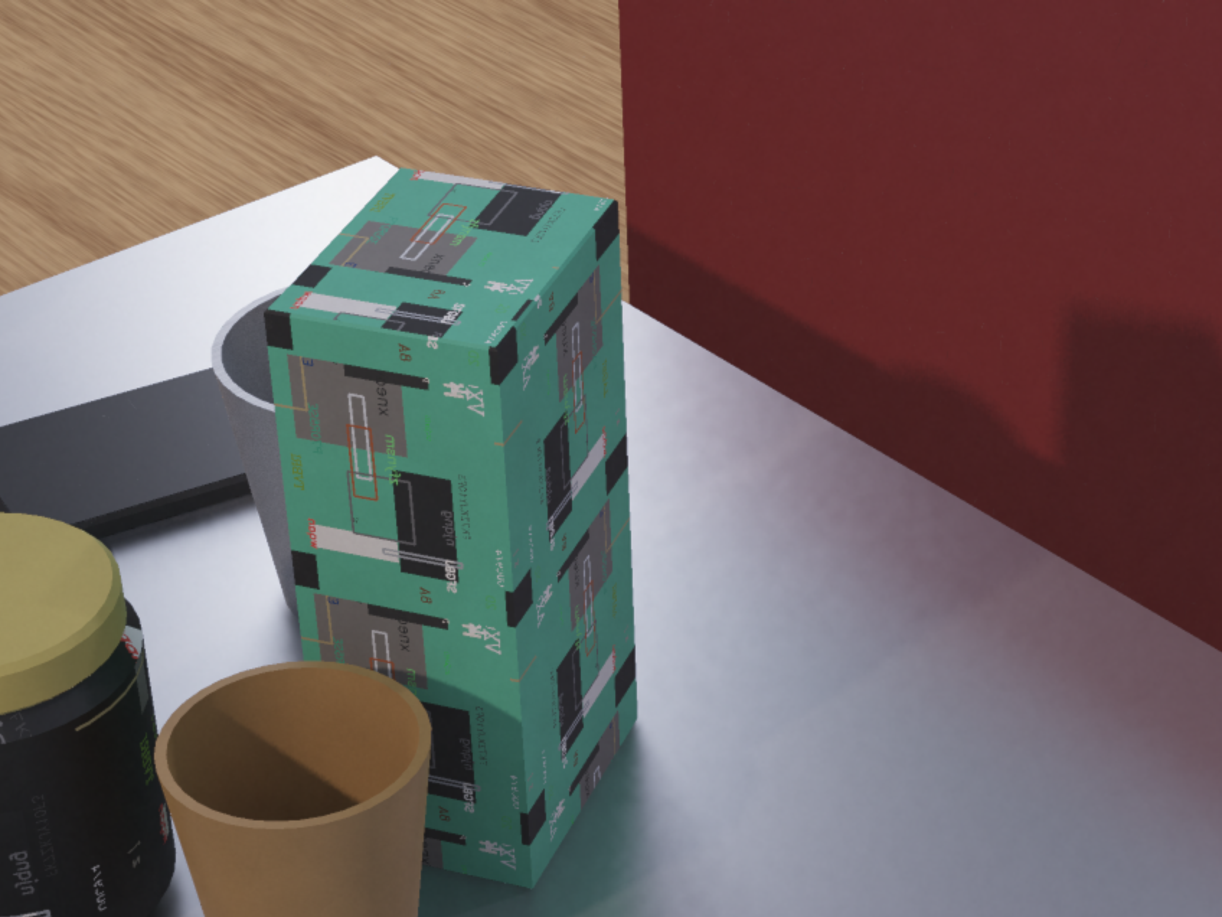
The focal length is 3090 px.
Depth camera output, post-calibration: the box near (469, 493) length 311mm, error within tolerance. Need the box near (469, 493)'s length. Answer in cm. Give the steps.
Real span = 31.1 cm (from the question)
So the length is 31.1 cm.
